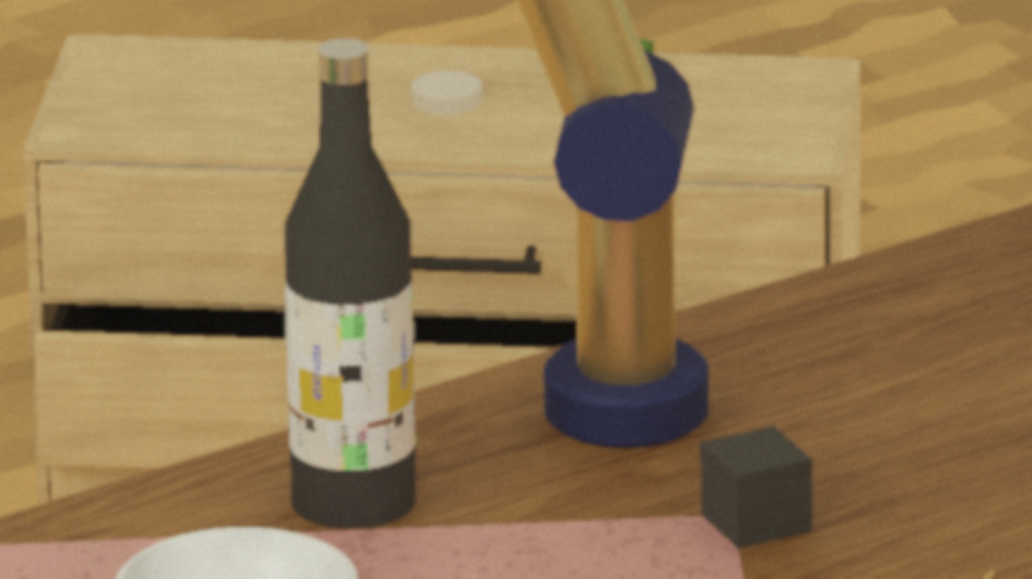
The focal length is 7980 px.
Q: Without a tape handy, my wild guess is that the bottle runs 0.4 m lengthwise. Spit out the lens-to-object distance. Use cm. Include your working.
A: Real size ~ 30.8 cm
Endpoints: (342, 38), (354, 528)
Apparent size = sqrt((354 - 342)**2 + (528 - 38)**2) = 490 px
Depth = focal length * real size / apparent size = 7980 * 30.8 / 490 = 501.6 cm
